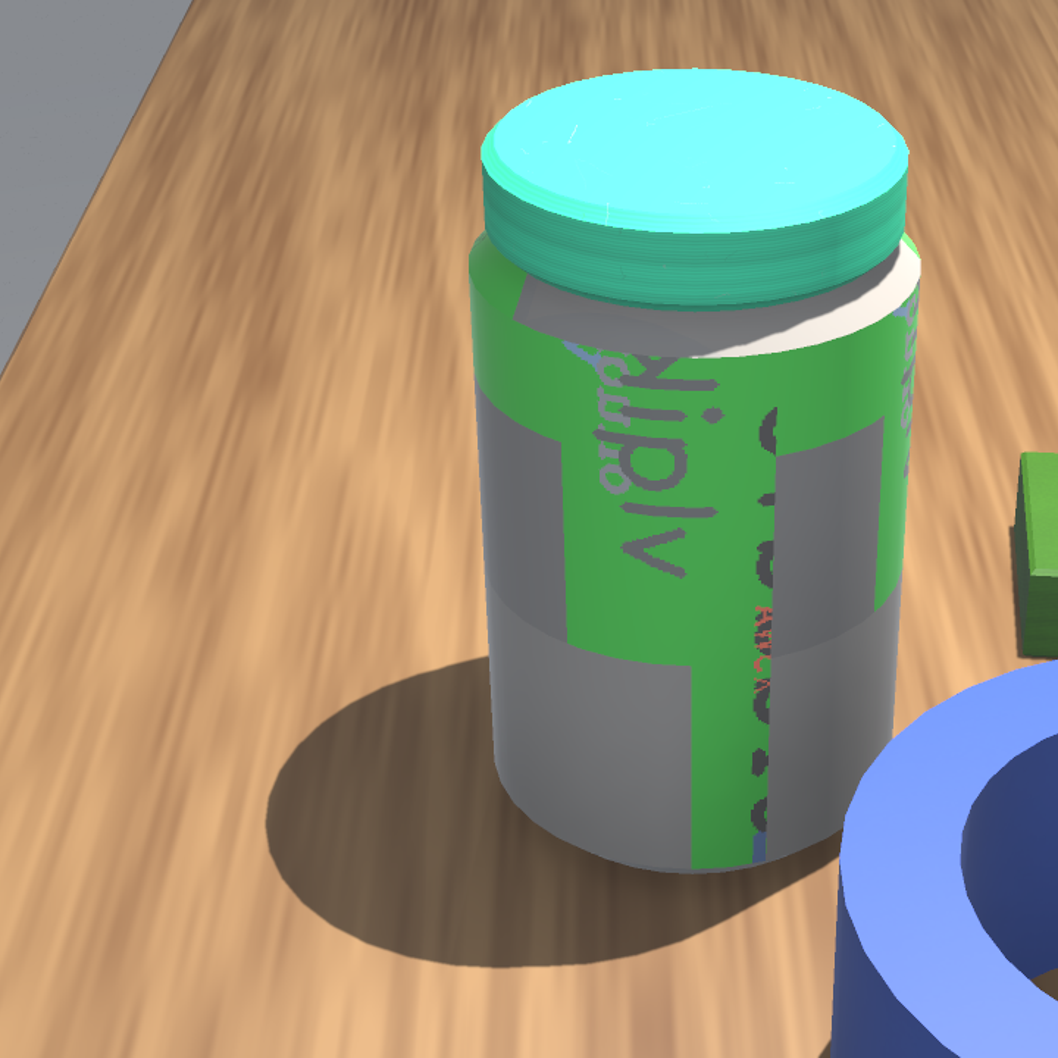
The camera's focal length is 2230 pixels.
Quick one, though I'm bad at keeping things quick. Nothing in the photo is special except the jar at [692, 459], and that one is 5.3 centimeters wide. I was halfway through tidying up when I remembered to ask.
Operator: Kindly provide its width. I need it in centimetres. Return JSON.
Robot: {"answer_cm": 5.3}
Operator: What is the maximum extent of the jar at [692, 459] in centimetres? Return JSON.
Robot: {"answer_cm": 10.3}
